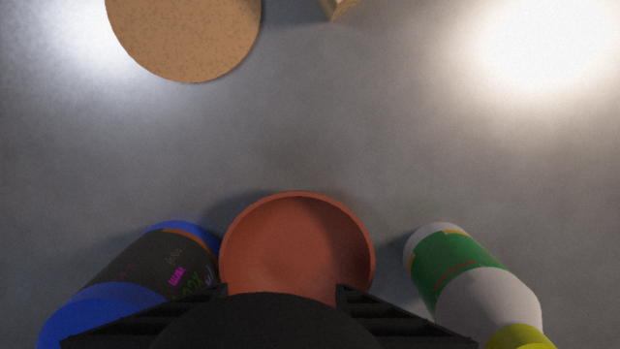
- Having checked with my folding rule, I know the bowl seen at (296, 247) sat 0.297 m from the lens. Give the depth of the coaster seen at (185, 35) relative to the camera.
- 0.258 m.
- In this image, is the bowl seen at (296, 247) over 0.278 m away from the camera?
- Yes.
